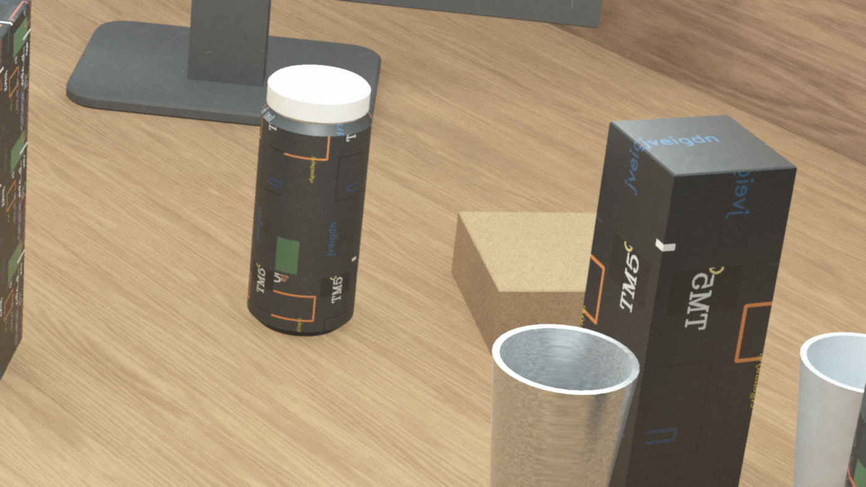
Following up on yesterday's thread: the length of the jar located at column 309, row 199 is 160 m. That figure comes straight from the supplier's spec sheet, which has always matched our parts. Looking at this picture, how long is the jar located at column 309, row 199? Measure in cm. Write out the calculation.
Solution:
160 m can't be right, so I'll go by the picture.
Distance: about 124.9 cm
Edge pixels: (299, 335), (320, 65)
Apparent size = sqrt((320 - 299)^2 + (335 - 65)^2) = 271 px
Focal length: about 2190 px
Real size = distance * apparent size / focal length = 124.9 * 271 / 2190 = 15.5 cm
